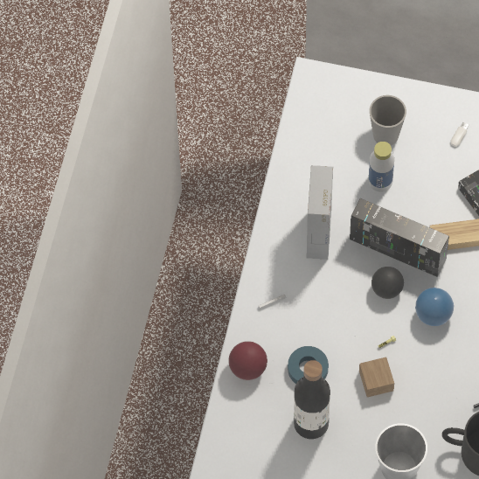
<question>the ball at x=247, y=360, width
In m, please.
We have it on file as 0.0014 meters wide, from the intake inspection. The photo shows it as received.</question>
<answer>It looks closer to 0.06 meters, so I'd double-check that 0.0014 meters.</answer>
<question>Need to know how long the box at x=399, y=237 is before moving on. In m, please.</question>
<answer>Approx. 0.18 meters.</answer>
